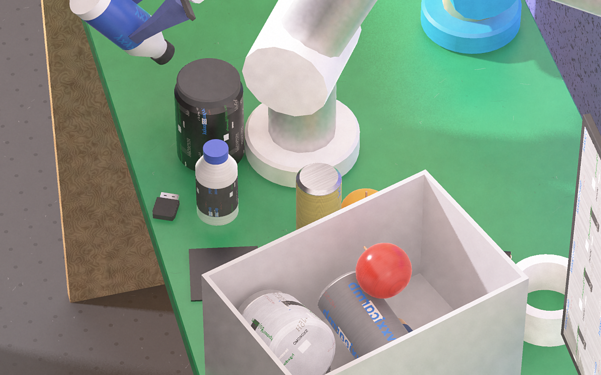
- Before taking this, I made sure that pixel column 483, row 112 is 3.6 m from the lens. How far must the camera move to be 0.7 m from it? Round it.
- 2.9 m
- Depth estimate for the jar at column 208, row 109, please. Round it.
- 3.4 m
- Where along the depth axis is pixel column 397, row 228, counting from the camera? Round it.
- 3.3 m
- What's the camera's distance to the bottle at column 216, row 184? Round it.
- 3.4 m
